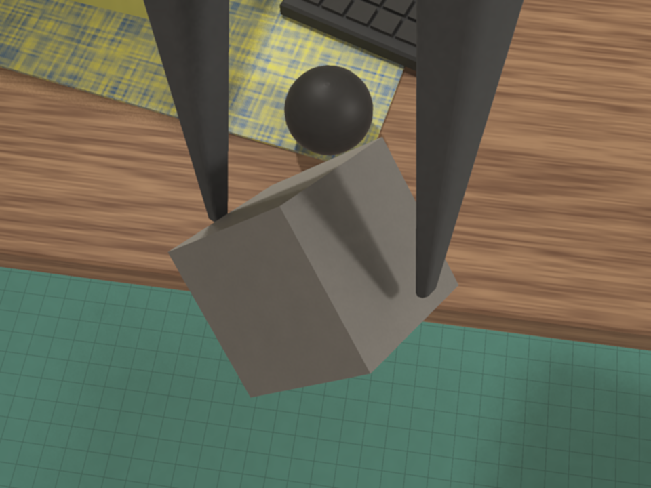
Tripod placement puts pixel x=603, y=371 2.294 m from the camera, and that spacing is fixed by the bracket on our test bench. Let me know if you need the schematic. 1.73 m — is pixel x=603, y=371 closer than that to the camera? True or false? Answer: false
